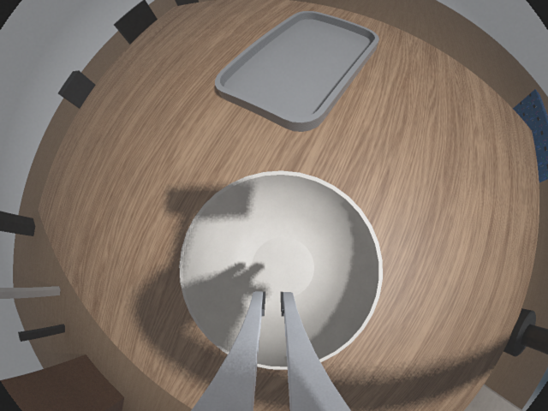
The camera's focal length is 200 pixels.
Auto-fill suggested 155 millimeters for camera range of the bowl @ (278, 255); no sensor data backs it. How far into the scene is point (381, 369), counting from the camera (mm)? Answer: I'd estimate 157 millimeters.
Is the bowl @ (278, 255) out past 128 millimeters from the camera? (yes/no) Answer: yes
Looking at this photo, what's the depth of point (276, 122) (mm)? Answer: Its depth is about 225 millimeters.
